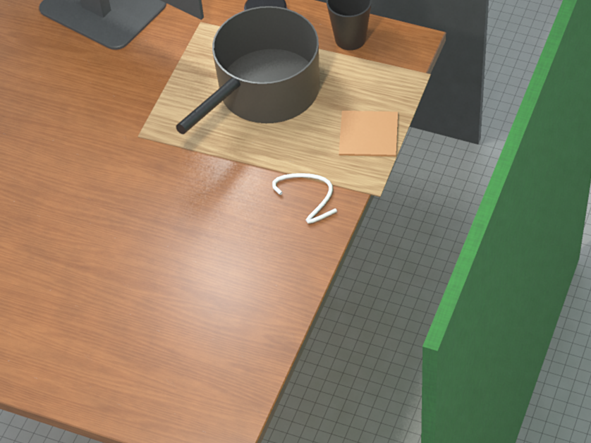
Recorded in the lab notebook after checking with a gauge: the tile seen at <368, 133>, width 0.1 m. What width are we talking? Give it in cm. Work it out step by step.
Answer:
Real size: about 10.0 cm (given)
Answer: 10.0 cm
